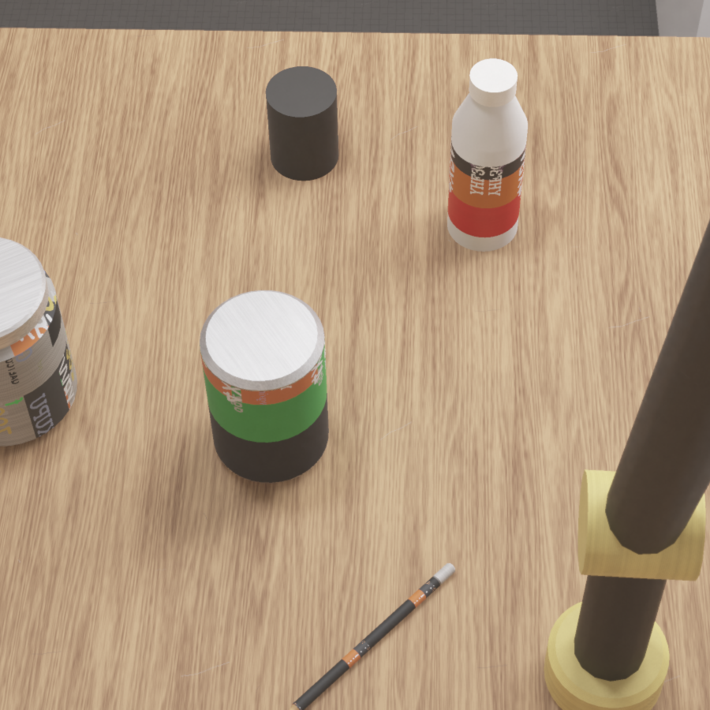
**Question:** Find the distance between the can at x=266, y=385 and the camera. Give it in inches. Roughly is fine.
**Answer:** 38 in

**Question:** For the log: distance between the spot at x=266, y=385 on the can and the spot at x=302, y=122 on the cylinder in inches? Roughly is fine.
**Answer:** 10 in

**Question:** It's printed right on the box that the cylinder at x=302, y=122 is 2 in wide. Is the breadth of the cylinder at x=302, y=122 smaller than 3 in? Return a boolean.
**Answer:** true

